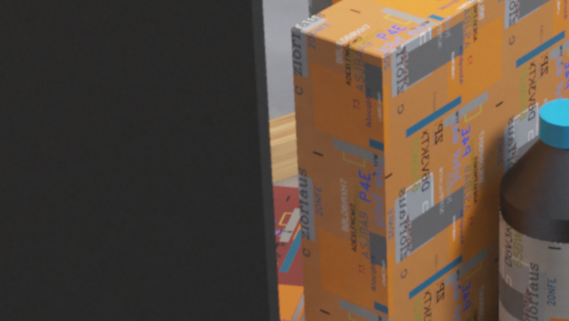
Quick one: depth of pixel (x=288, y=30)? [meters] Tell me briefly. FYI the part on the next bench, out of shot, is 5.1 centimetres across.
I'd estimate 1.489 m.
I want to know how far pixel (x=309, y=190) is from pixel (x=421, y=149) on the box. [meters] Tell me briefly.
They're about 0.063 m apart.
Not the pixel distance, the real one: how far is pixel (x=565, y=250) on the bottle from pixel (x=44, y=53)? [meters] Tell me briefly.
approx 0.45 m
